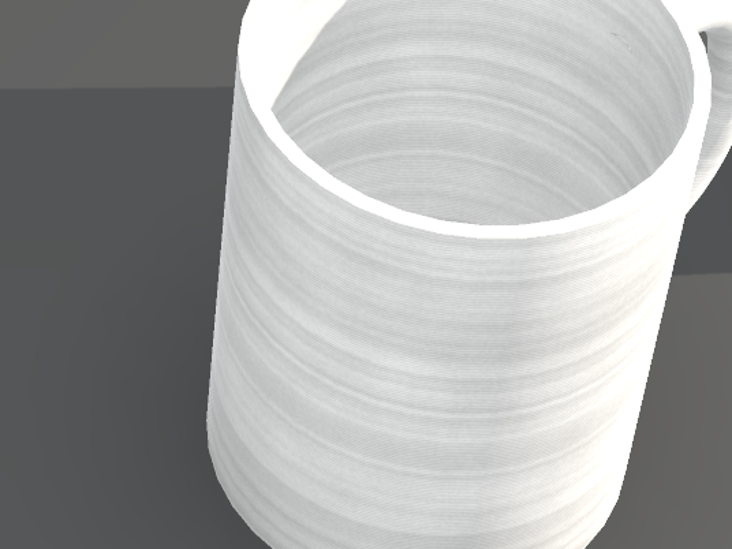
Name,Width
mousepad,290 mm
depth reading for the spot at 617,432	631 mm
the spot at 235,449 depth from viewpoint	641 mm
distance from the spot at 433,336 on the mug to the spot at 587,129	77 mm
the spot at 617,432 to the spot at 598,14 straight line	77 mm
